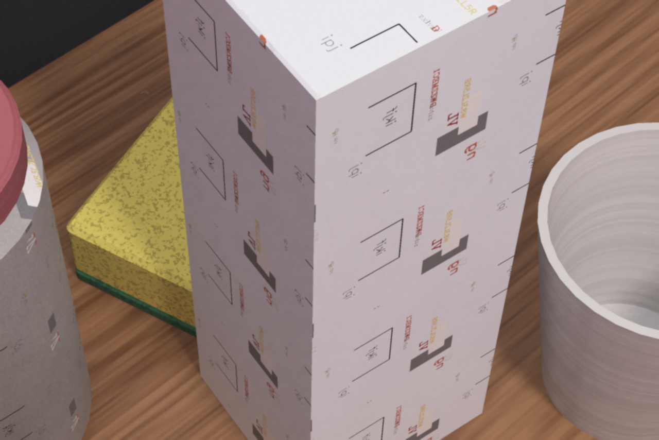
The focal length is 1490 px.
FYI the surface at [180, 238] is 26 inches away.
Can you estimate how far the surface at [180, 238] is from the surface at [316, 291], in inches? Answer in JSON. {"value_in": 7.3}
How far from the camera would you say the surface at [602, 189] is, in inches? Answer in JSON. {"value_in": 24.8}
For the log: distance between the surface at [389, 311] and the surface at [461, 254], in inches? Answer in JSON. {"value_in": 1.3}
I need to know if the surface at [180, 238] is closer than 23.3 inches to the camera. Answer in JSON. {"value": false}
